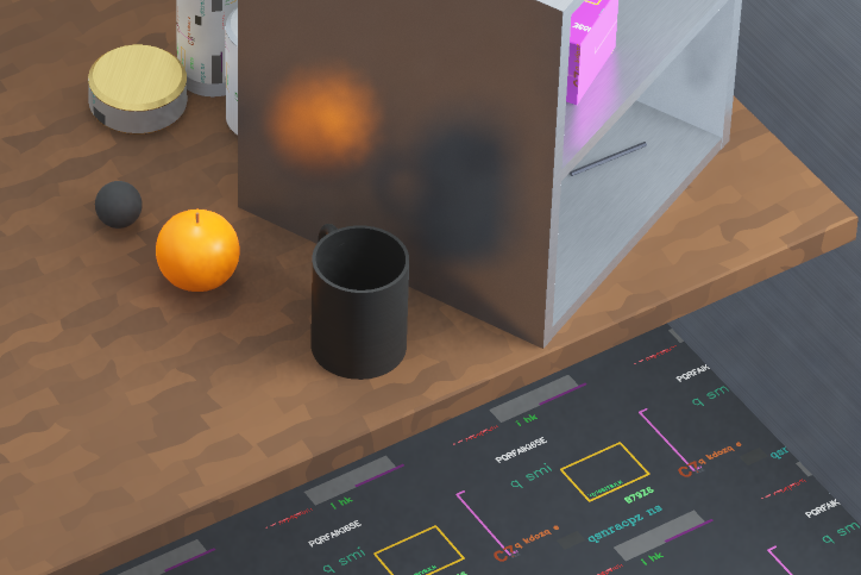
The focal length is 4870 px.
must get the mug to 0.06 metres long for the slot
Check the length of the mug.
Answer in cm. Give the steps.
Distance ≈ 395.6 cm
Opposite edges: (358, 379), (361, 226)
Apparent span = sqrt((361 - 358)^2 + (379 - 226)^2) = 153 px
Actual span = distance * apparent span / focal length = 395.6 * 153 / 4870 = 12.4 cm
